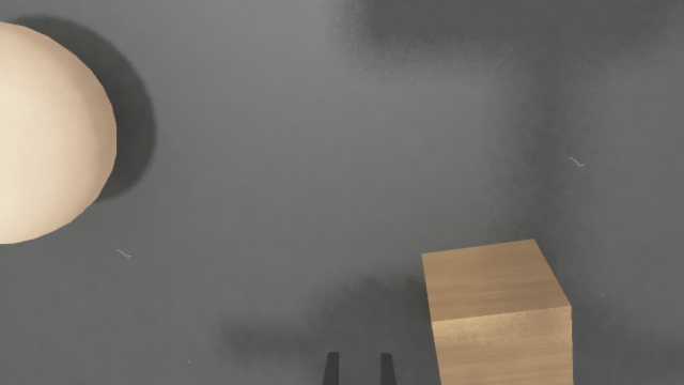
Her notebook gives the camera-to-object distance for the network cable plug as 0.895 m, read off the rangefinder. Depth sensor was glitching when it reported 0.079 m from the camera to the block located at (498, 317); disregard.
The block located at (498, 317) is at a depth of 0.137 m.
